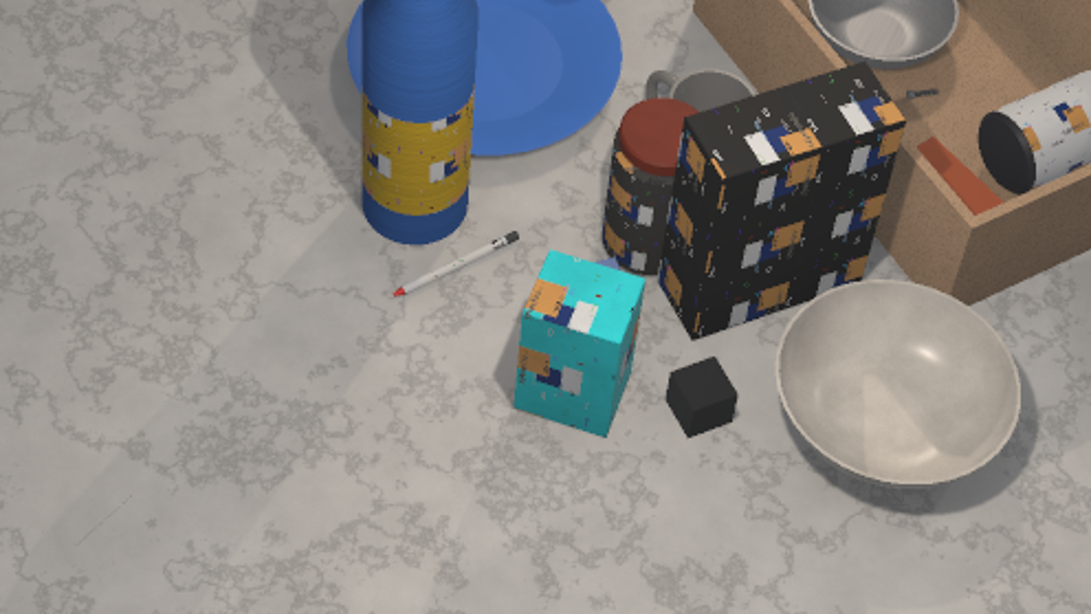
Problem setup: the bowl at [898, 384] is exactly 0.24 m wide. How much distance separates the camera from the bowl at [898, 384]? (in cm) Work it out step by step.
Actual size: about 24.0 cm (your figure)
Edge pixels: (777, 384), (1019, 384)
Size in pixels = 1019 - 777 = 242 px
Focal length: about 2340 px
Depth = focal length * actual size / size in pixels = 2340 * 24.0 / 242 = 232.1 cm
